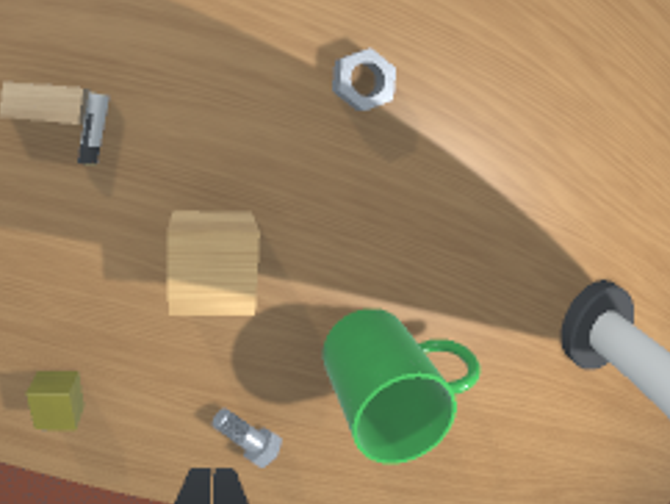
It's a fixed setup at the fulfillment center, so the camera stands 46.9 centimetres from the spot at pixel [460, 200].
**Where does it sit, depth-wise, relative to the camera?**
46.9 centimetres

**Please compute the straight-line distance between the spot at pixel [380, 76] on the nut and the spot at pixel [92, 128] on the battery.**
about 23.5 centimetres

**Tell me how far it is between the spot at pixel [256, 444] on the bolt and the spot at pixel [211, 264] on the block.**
about 20.9 centimetres

